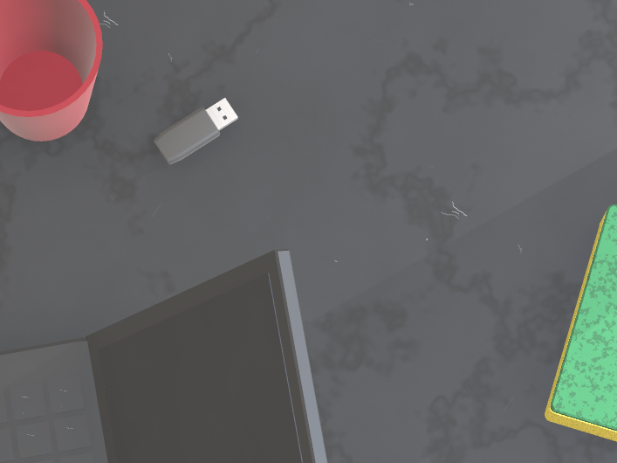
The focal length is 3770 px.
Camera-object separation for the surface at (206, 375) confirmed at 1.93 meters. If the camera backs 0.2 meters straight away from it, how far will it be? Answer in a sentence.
That would be 2.13 meters.
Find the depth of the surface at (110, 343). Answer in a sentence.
It's 2.01 meters away.
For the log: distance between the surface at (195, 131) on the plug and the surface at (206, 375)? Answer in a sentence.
It comes to 0.18 meters.
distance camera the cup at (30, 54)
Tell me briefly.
2.07 meters.
